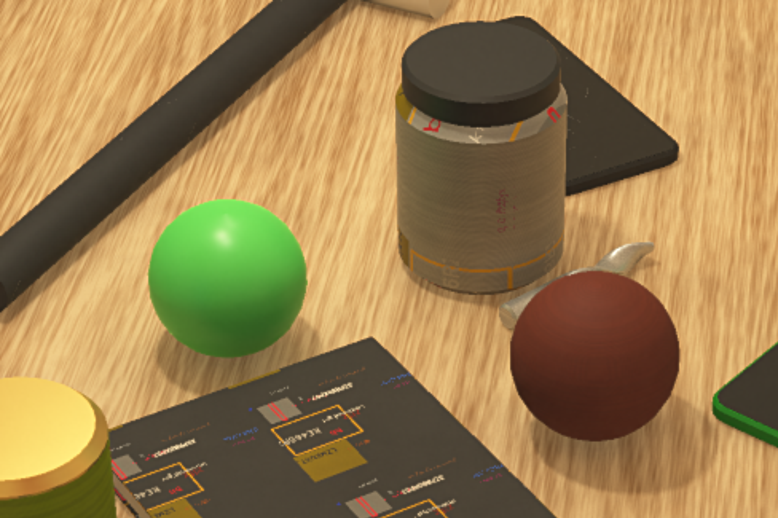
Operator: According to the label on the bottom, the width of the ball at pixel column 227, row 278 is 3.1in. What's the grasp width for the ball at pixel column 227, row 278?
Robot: 3.1in
